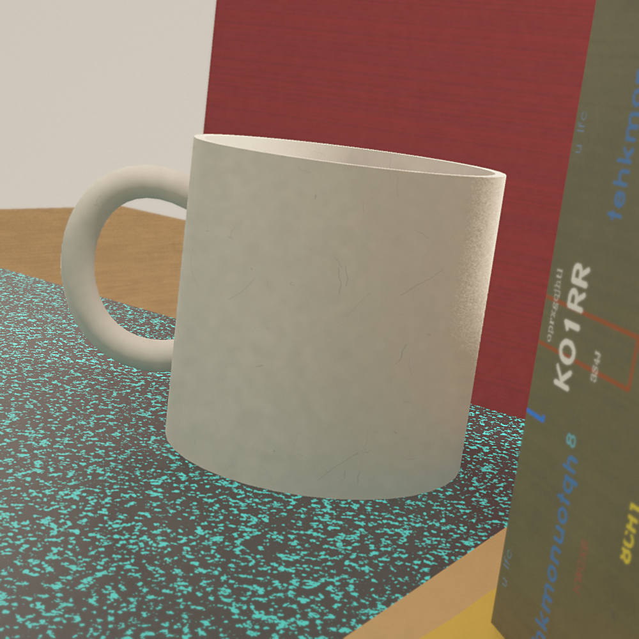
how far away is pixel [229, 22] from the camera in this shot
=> About 78.6 cm.
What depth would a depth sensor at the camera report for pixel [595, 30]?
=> About 19.7 cm.
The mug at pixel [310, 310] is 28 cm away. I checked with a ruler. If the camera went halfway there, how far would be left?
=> 14 cm.
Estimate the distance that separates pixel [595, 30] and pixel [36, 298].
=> About 34 cm.
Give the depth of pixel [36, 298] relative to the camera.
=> About 48.5 cm.
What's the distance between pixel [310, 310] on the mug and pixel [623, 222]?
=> About 11 cm.
